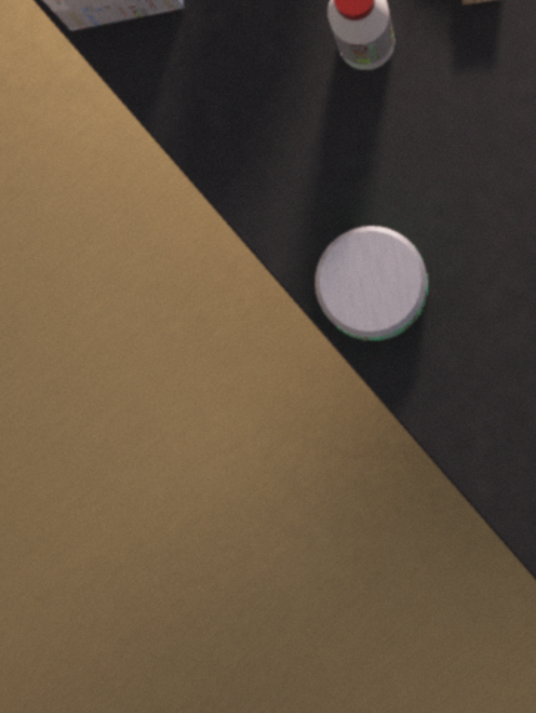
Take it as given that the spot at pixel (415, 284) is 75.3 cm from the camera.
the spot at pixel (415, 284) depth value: 75.3 cm
